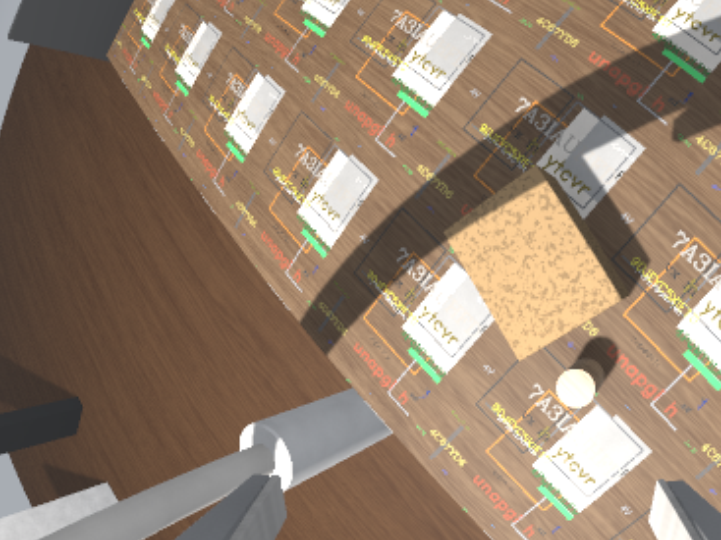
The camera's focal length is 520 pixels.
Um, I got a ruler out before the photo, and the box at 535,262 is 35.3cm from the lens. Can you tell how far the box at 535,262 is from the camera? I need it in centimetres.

35.3 cm

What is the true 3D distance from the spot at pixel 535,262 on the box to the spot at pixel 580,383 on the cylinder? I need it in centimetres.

9.8 cm

